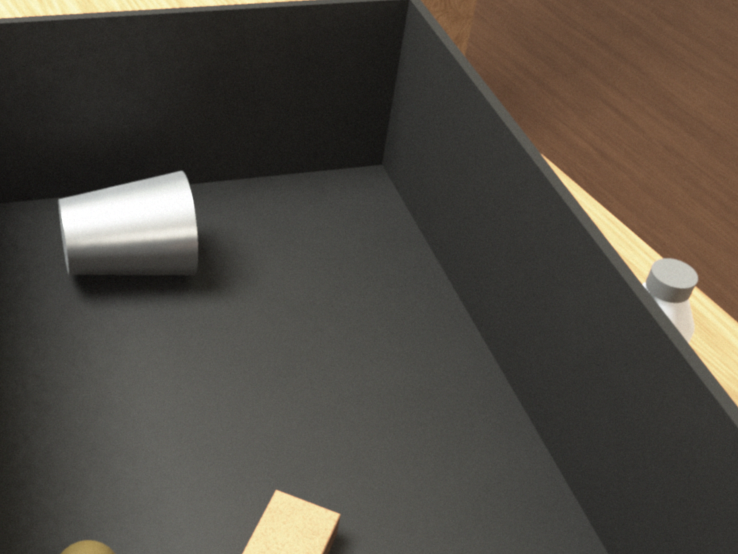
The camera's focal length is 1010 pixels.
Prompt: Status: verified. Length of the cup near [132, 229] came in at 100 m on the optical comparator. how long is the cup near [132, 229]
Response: About 100 millimetres, going by the photo. Is 100 m a typo?

